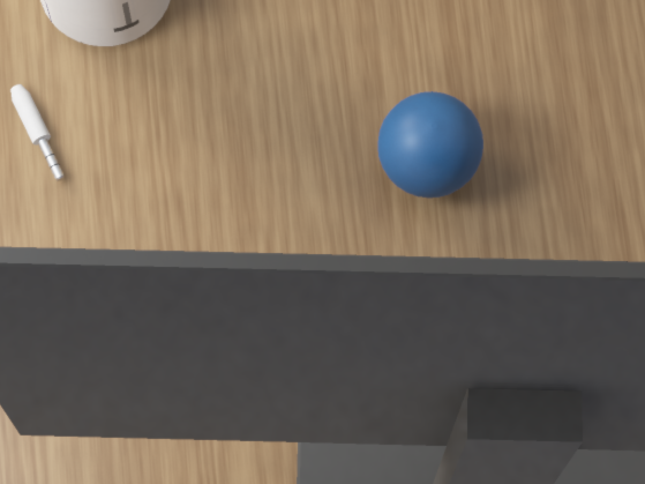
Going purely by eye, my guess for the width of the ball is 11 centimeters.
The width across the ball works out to 6 centimeters.
